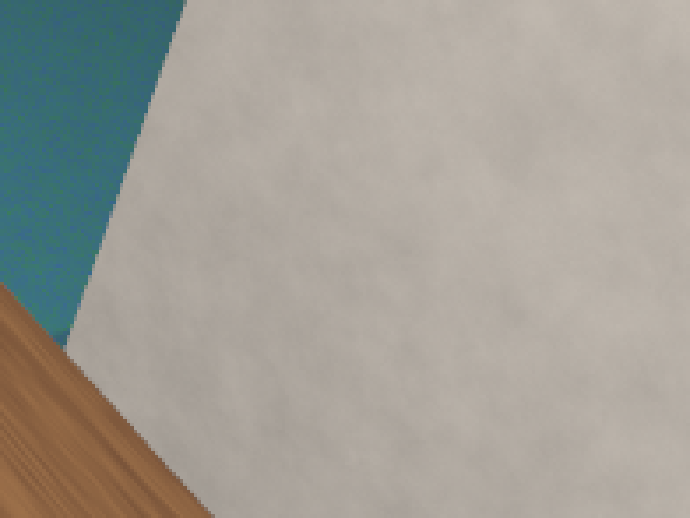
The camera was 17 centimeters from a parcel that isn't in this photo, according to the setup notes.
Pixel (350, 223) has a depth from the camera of 75.1 centimeters.
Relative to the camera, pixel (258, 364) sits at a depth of 86.7 centimeters.
